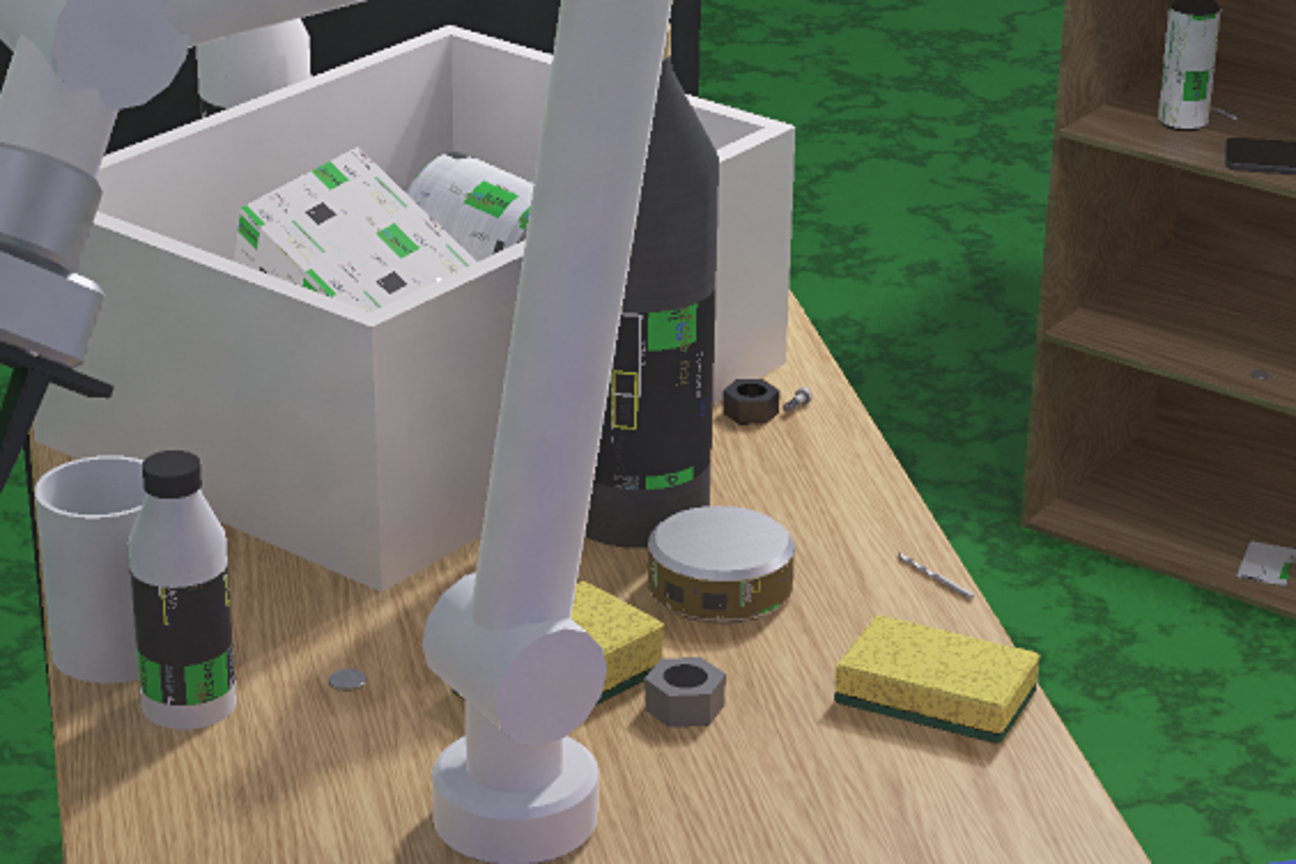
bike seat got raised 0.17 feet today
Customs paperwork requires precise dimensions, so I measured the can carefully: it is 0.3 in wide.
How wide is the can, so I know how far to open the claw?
That 0.3 in doesn't fit this picture. I'd estimate 0.3 feet.
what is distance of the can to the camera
About 5.5 feet.
